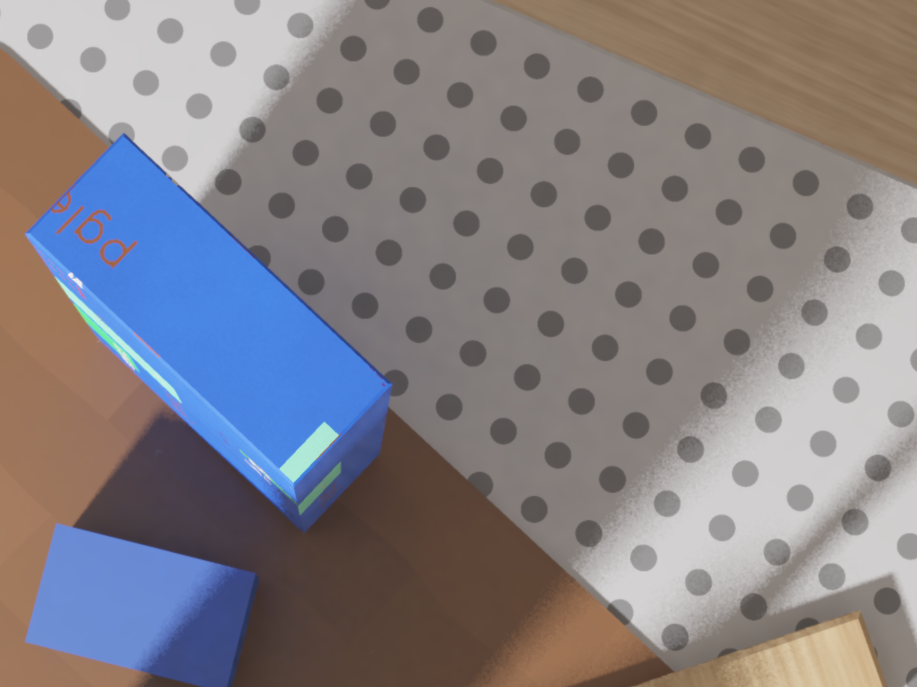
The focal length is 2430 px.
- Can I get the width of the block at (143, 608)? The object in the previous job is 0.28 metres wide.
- about 0.036 metres
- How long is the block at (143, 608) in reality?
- about 0.062 metres
